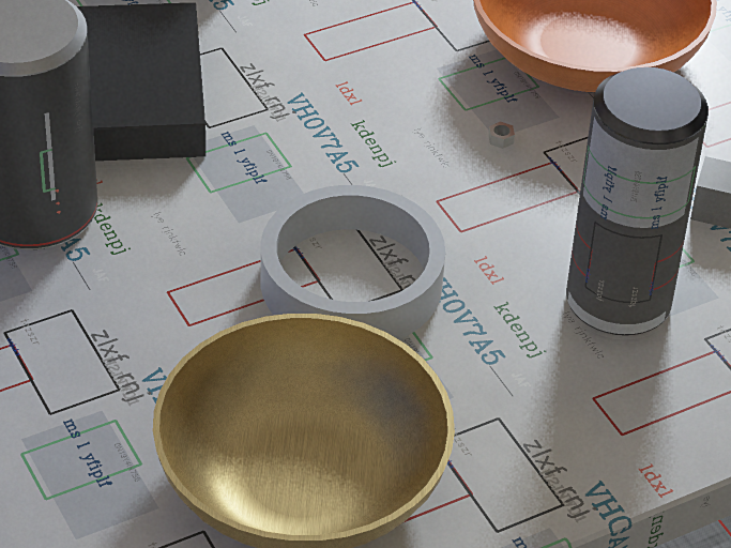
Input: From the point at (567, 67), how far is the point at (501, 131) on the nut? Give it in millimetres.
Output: Approximately 50 mm.
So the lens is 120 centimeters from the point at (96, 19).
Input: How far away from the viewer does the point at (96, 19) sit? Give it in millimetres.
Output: You said it's 1200 mm.
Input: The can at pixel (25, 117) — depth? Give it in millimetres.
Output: 1038 mm.
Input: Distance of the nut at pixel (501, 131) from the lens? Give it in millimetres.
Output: The camera is 1179 mm from the nut at pixel (501, 131).
